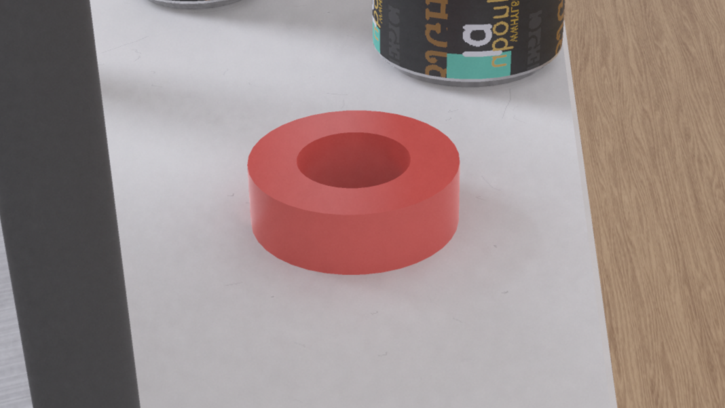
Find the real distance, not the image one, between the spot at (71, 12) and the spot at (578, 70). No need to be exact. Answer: About 201 cm.
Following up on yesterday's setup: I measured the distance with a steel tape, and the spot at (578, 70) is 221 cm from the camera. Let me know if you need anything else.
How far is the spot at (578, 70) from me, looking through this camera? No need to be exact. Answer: 221 cm.
